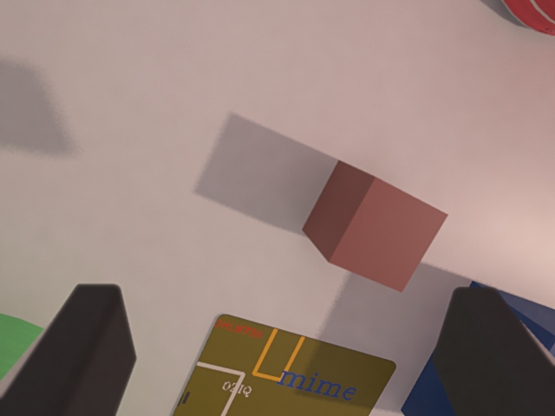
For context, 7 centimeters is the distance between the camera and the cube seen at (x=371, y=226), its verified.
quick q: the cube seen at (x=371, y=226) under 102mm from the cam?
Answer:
Yes
